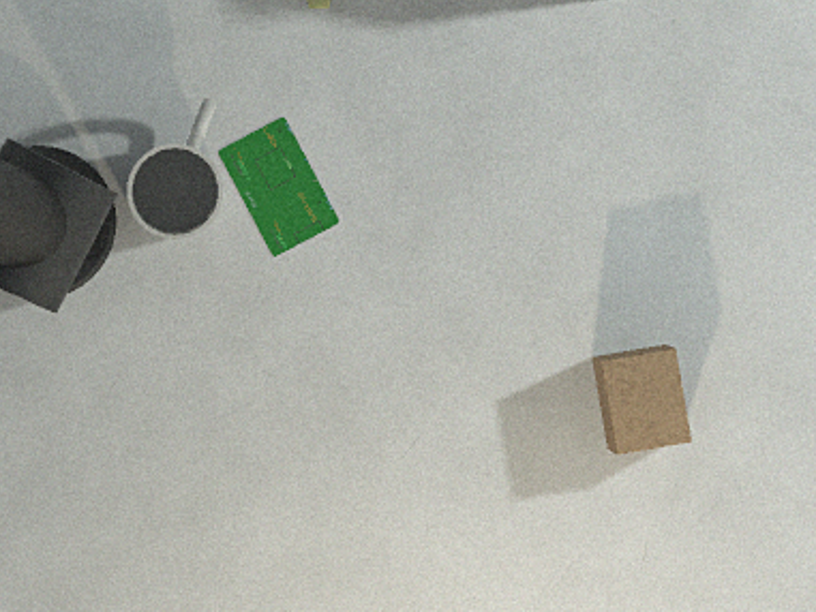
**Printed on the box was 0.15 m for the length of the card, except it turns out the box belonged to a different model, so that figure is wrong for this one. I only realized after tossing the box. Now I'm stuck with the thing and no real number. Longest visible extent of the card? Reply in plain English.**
The true length of the card, not its pixel size, is 0.08 m.

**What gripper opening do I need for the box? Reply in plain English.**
The box measures 0.06 m across.

